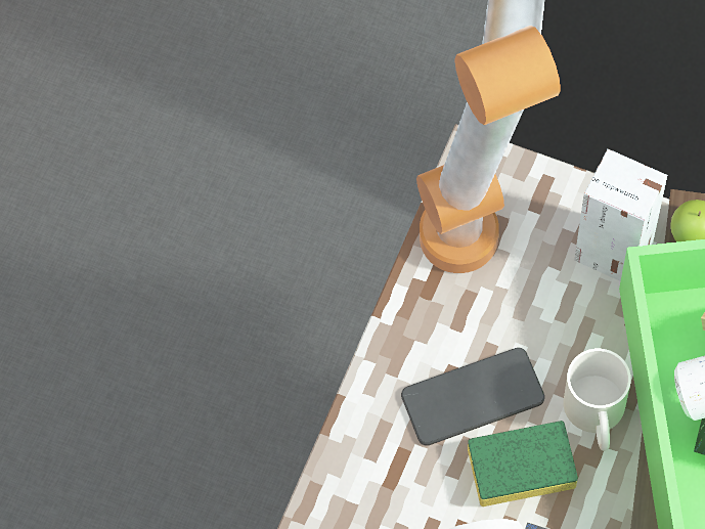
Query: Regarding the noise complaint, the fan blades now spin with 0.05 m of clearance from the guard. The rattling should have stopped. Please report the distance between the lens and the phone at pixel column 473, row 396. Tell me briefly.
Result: About 2.7 m from the camera.
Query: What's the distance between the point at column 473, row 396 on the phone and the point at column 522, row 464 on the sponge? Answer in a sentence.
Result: They're about 0.11 m apart.
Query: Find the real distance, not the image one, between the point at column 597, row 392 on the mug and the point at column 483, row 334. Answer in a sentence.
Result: It's about 0.15 m.
